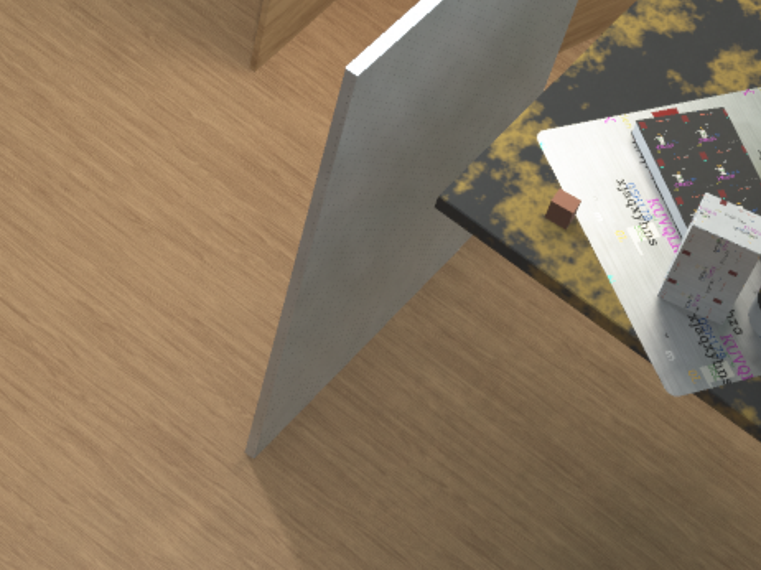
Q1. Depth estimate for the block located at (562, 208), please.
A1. 9.5 ft

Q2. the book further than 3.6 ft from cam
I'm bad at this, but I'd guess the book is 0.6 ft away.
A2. Yep

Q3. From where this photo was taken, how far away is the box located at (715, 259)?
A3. 9.2 ft

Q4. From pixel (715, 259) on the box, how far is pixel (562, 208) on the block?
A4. 0.8 ft

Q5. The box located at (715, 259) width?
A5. 0.3 ft

